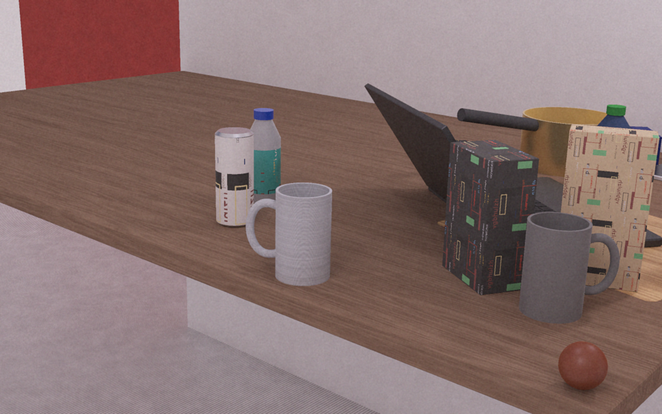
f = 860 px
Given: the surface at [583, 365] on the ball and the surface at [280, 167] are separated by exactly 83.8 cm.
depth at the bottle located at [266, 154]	162.8 cm
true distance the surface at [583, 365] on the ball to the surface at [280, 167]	83.8 cm
